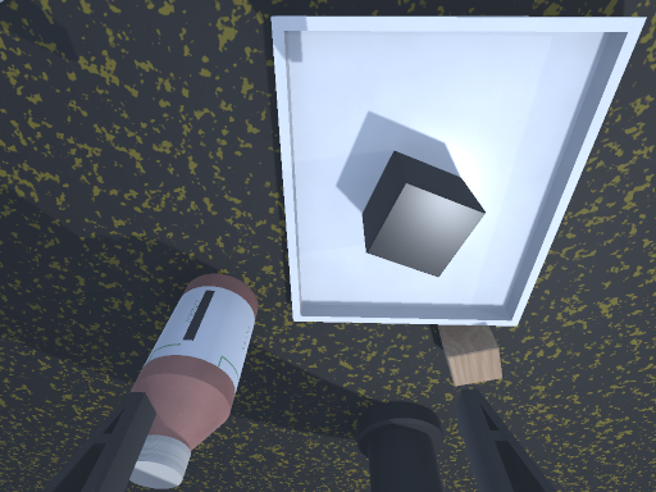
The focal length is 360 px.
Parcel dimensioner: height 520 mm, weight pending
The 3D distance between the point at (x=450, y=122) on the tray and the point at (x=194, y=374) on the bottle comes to 205 mm.
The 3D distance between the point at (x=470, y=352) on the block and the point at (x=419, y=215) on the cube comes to 135 mm.
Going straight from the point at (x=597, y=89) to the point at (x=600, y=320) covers 195 mm.
